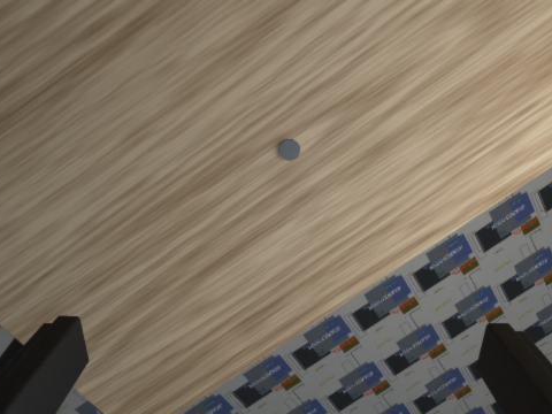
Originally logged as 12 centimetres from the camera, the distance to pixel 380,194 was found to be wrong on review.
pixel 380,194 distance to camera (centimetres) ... 36
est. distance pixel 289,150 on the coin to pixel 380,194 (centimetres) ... 9
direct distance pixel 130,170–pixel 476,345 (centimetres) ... 143
